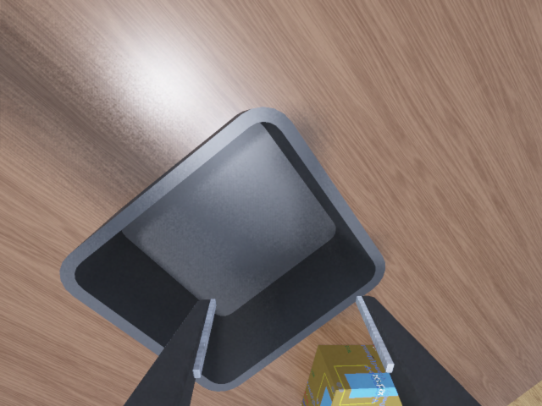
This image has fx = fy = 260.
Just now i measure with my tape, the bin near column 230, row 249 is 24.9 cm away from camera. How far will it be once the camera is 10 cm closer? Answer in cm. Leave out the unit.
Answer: 14.9
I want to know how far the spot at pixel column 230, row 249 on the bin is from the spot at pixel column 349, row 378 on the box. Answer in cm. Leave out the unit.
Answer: 18.8
